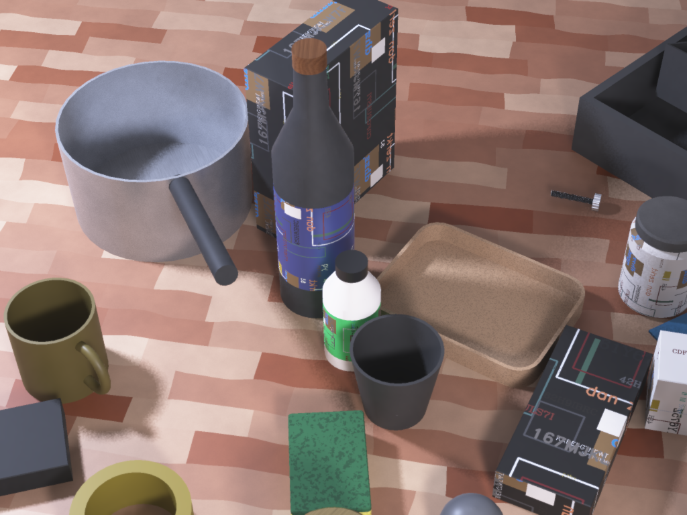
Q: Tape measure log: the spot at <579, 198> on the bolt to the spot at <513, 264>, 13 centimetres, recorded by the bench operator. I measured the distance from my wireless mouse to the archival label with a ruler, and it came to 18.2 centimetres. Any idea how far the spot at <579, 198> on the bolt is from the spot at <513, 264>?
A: 13 centimetres.
